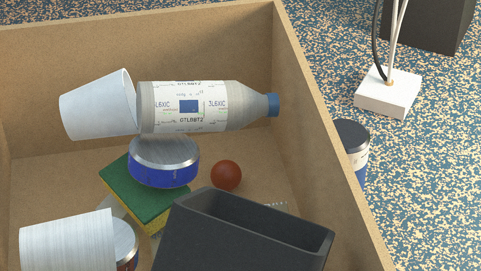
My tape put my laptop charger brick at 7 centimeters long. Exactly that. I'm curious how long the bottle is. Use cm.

Roughly 17.2 centimeters.

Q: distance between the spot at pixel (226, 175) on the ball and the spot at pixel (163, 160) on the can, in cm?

Roughly 15.7 centimeters.

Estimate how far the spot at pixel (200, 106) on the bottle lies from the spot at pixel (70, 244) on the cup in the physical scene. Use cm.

Roughly 23.2 centimeters.

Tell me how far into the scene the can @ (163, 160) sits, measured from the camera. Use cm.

Roughly 94.3 centimeters.

